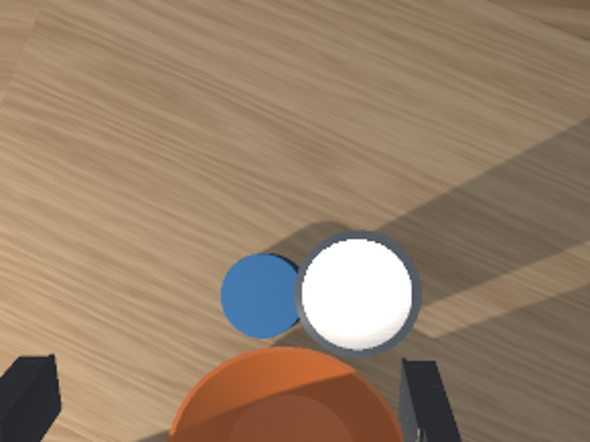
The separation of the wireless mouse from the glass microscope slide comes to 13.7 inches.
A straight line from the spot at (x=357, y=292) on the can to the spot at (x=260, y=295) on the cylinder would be 5.1 inches long.
